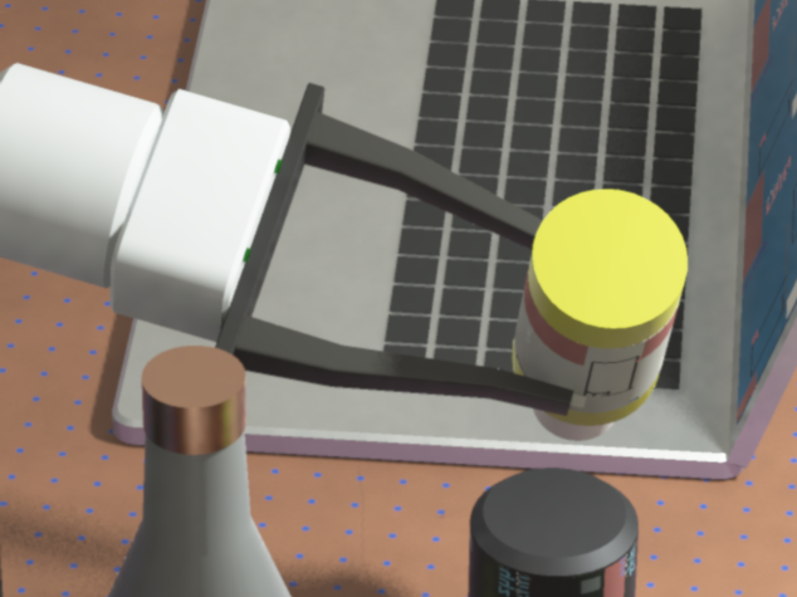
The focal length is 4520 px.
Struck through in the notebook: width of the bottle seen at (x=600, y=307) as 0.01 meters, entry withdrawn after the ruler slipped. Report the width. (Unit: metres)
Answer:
0.05 meters
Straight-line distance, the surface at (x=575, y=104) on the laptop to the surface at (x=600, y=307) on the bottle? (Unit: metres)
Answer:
0.42 meters
